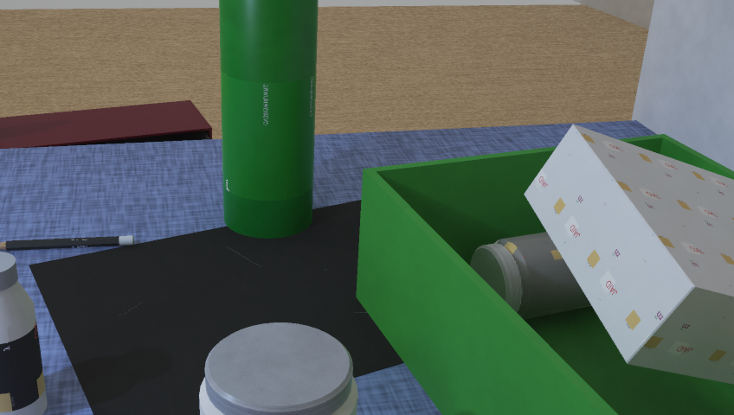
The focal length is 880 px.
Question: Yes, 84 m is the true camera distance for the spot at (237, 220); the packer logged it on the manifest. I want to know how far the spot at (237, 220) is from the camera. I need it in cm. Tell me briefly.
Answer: Roughly 84.5 cm. The 84 m figure must have the wrong number or unit.

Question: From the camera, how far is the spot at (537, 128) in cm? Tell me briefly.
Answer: Around 115.8 cm.

